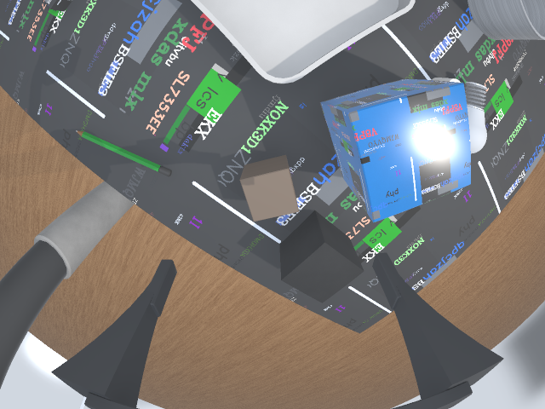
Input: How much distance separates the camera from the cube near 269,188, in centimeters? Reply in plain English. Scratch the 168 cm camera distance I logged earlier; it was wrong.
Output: The cube near 269,188 has a depth from the camera of 20.3 cm.
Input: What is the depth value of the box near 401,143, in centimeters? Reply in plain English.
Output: The camera sees the box near 401,143 at a depth of 13.6 cm.
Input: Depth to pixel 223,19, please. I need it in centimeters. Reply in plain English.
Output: The distance between the lens and pixel 223,19 is 16.9 cm.
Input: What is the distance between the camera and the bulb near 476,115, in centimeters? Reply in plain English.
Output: Seen from the camera, the bulb near 476,115 lies at a depth of 17.2 cm.
